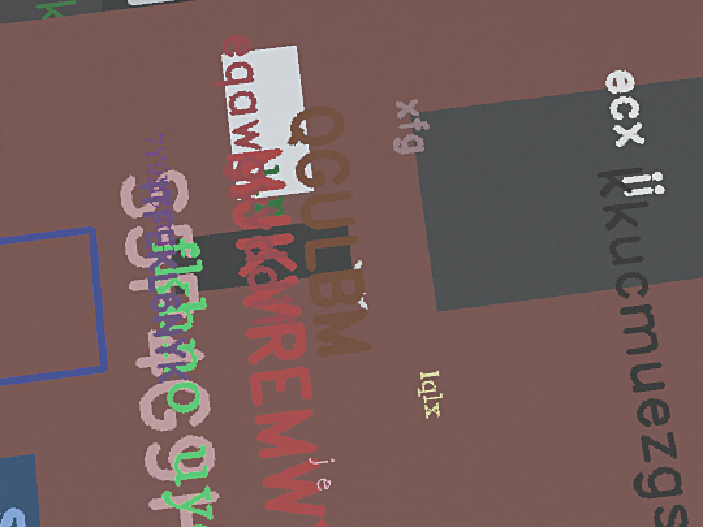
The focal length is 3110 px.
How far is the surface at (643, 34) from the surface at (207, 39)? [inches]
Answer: 1.8in.
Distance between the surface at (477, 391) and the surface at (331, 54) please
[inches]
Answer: 1.6in.
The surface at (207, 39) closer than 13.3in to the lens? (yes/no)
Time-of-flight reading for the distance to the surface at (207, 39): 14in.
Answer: No.
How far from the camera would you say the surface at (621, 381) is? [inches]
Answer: 13.2in.
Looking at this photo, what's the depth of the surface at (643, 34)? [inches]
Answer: 13.9in.
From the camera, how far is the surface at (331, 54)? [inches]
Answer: 13.9in.
